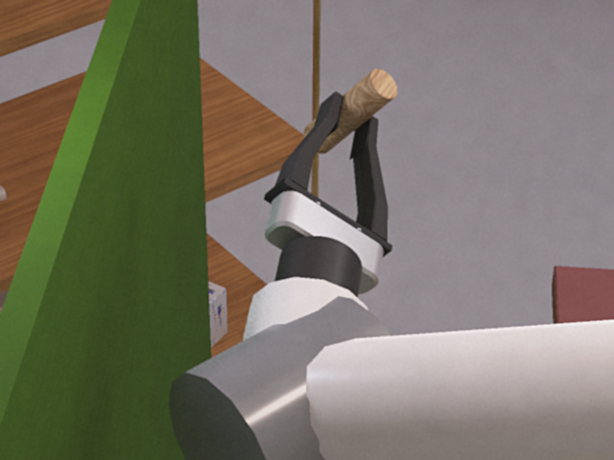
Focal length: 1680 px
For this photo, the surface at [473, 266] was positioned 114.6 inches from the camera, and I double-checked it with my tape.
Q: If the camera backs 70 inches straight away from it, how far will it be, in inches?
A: 184.6
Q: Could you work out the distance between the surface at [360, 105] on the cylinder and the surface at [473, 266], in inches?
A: 68
